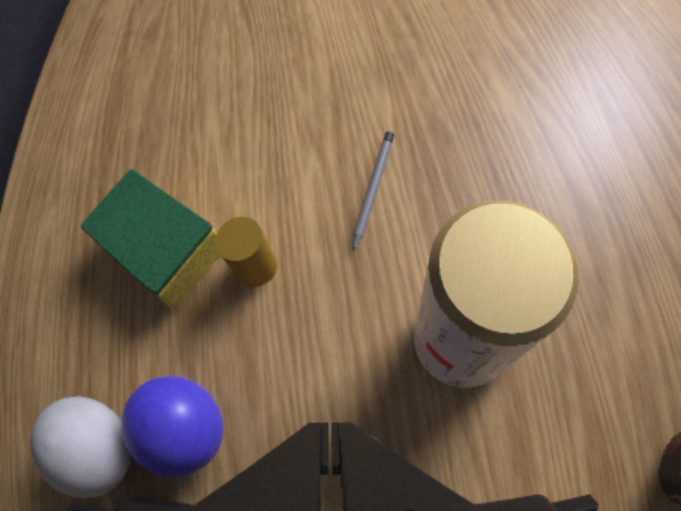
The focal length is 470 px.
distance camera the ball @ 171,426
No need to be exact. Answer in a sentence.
The ball @ 171,426 sits about 23 cm away.
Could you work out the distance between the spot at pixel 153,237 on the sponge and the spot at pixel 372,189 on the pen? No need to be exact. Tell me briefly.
Close to 16 cm.
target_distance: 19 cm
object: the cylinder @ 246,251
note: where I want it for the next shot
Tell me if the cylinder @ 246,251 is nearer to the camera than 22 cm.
no
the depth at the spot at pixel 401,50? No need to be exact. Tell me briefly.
41 cm.
